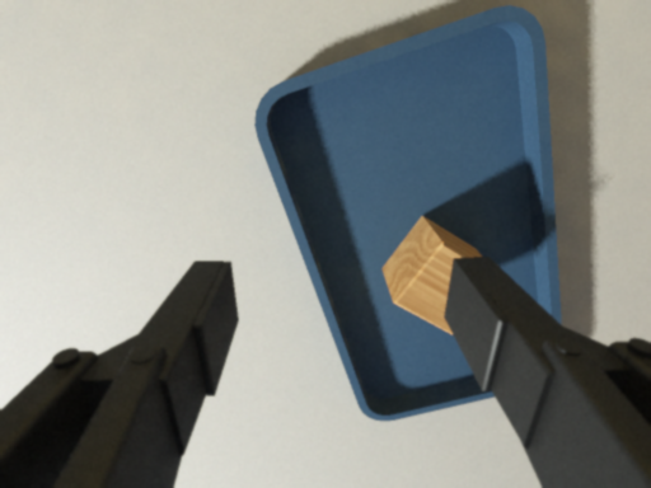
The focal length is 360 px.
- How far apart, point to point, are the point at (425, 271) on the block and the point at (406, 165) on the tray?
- Measured in 3D, the distance from the point at (425, 271) on the block to the point at (406, 165) on the tray is 7.7 centimeters.
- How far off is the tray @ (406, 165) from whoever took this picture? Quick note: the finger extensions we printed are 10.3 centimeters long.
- The range from the camera to the tray @ (406, 165) is 25.6 centimeters.
